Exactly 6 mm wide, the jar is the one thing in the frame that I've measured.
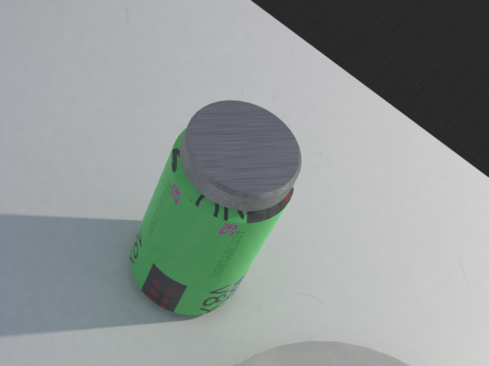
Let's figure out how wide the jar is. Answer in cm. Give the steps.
6 mm can't be right, so I'll go by the picture.
Depth: about 55.1 cm
Edges: (157, 184), (270, 232)
Size in the image = sqrt((270 - 157)^2 + (232 - 184)^2) = 123 px
Focal length: about 1060 px
Actual size = depth * size in the image / focal length = 55.1 * 123 / 1060 = 6.4 cm
